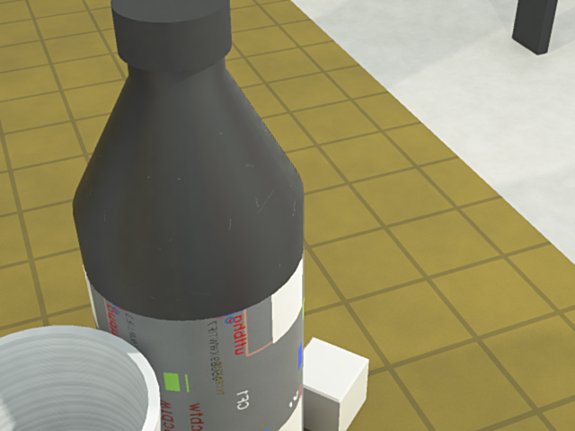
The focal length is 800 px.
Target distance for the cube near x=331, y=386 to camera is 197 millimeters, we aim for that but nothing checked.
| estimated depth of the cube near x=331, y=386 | 323 millimeters |
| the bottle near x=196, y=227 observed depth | 211 millimeters |
